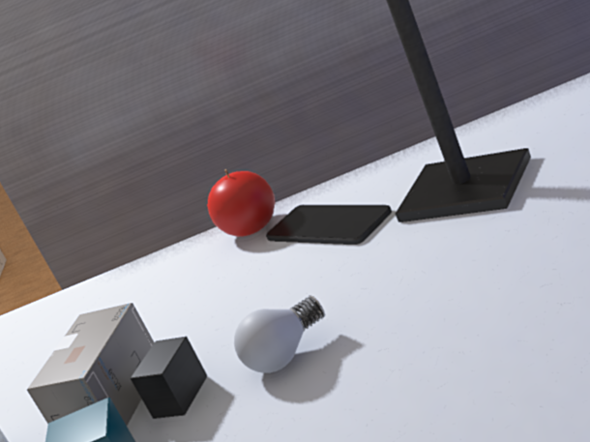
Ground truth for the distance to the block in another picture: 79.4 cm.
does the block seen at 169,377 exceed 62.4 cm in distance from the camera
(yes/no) Yes.
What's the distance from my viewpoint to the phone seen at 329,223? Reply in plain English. About 112.6 cm from the camera.
